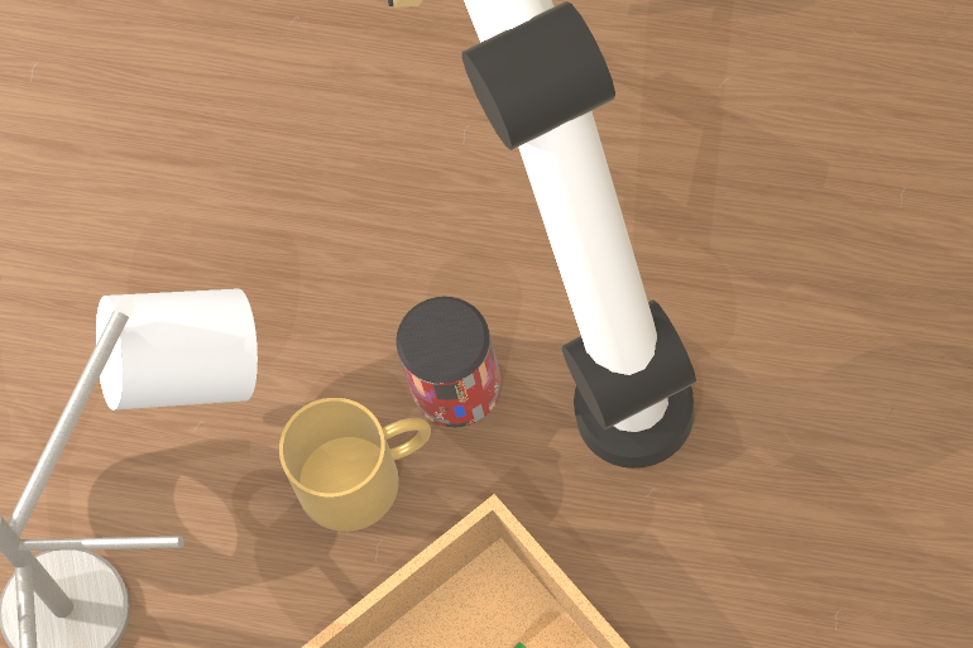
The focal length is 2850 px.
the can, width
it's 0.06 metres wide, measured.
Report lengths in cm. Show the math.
Physical size ~ 6.0 cm (from the question)
Answer: 6.0 cm
